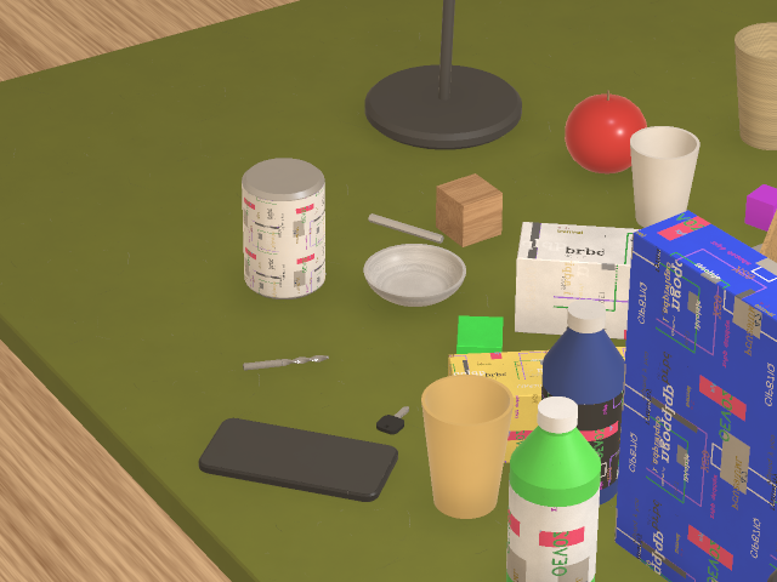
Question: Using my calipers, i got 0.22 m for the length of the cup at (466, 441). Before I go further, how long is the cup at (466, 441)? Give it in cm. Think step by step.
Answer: Physical span = 22.0 cm (from the question)
Answer: 22.0 cm
